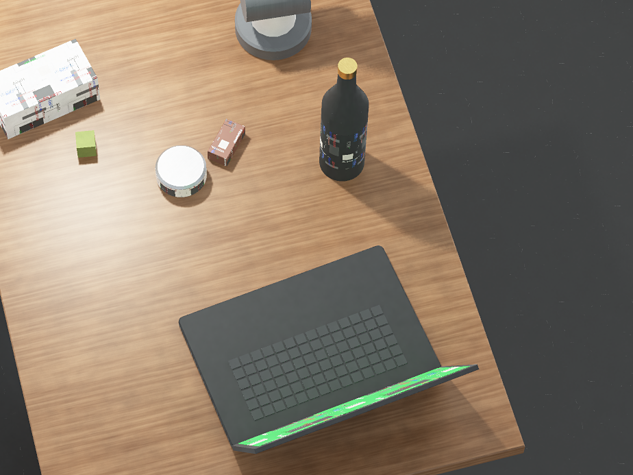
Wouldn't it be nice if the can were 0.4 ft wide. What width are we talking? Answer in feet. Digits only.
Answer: 0.3
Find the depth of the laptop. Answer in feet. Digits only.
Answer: 11.7
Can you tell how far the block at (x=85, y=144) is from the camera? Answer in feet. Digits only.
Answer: 12.3
